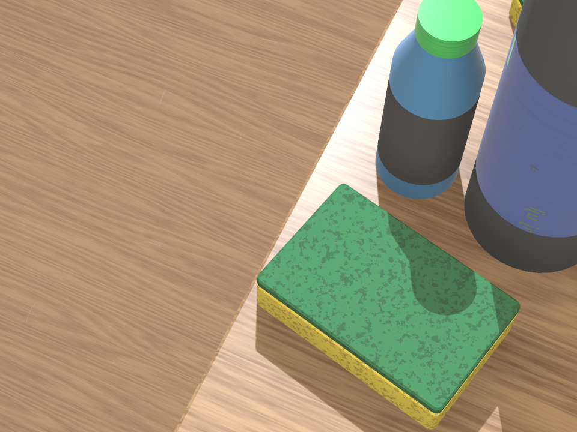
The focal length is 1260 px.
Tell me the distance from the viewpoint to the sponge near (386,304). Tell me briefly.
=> Along the camera's viewing axis, the sponge near (386,304) is 617 millimetres out.
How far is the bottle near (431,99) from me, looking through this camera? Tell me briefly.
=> The bottle near (431,99) has a depth from the camera of 601 millimetres.
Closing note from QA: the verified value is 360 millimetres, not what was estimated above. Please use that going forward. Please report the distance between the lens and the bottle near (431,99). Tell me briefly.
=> The bottle near (431,99) sits 360 millimetres from the camera.
